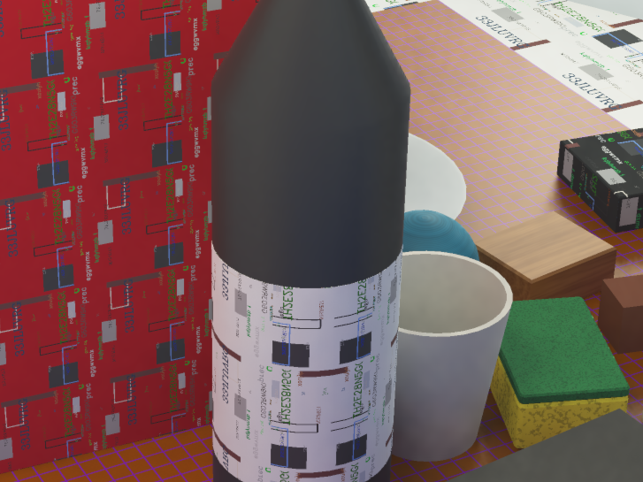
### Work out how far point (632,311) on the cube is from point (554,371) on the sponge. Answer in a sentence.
A string stretched from point (632,311) on the cube to point (554,371) on the sponge would measure 8.9 cm.

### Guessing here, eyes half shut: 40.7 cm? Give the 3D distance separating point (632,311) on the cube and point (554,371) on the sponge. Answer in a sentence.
The Euclidean distance from point (632,311) on the cube to point (554,371) on the sponge measures 8.9 cm.

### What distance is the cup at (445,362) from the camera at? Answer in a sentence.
Seen from the camera, the cup at (445,362) lies at a depth of 95.4 cm.

